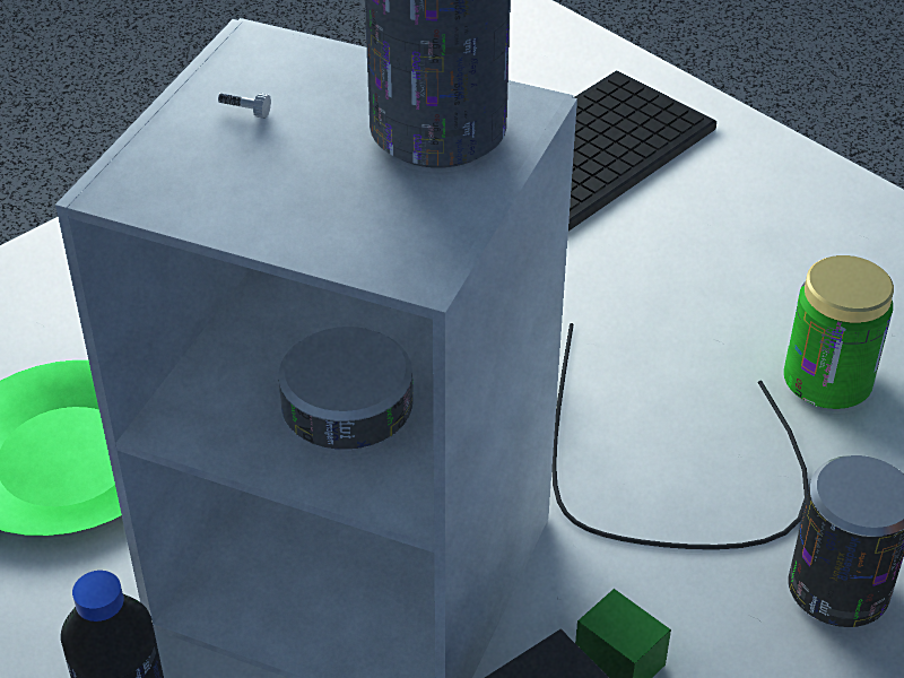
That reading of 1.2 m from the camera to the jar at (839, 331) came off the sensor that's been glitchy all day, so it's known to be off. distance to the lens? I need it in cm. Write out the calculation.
Actual size ~ 12.5 cm
Endpoints: (820, 405), (857, 256)
Apparent size = sqrt((857 - 820)**2 + (405 - 256)**2) = 154 px
Focal length ~ 1580 px
Depth = focal length * actual size / apparent size = 1580 * 12.5 / 154 = 128.2 cm
